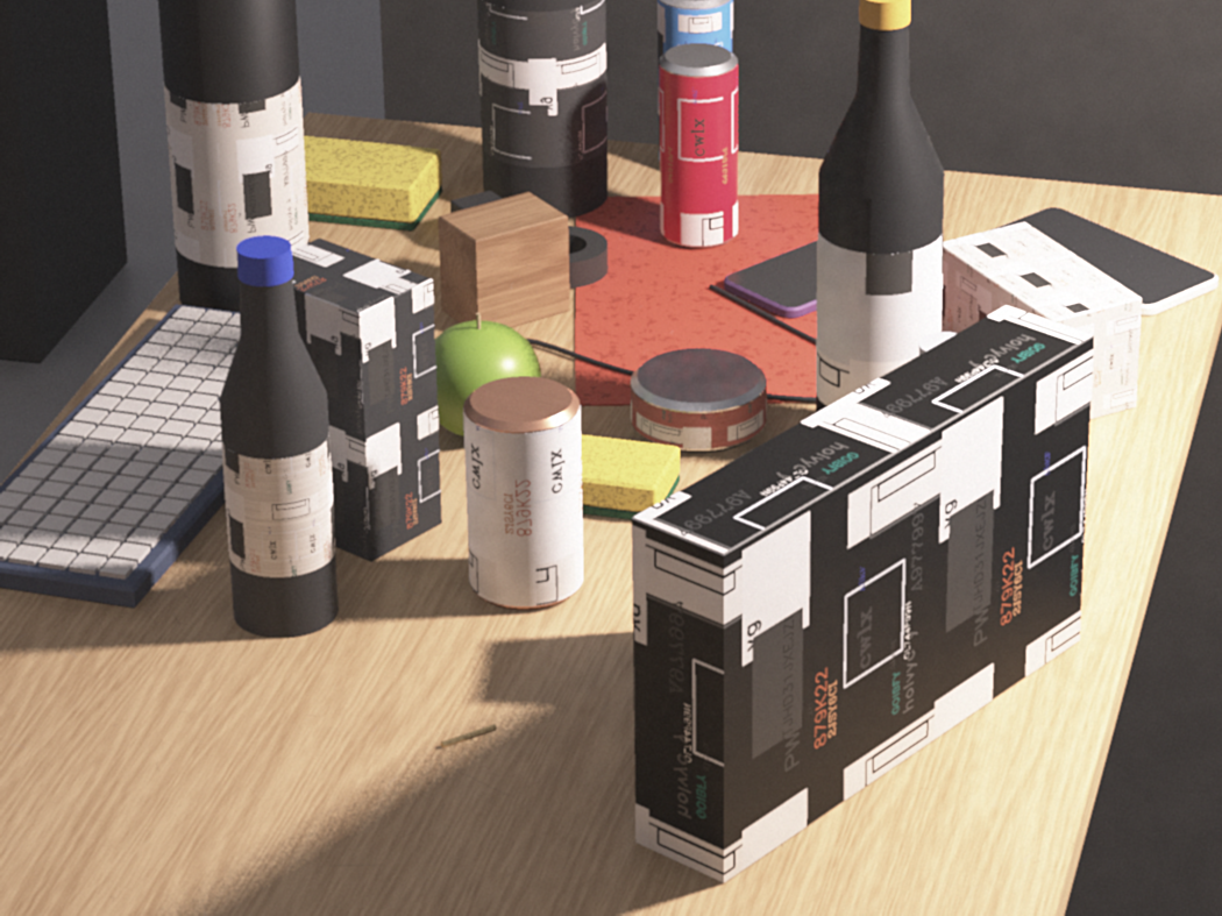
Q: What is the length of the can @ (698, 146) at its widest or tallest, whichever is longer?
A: 14 cm
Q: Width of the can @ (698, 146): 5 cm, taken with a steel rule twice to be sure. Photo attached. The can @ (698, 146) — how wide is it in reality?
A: 5 cm
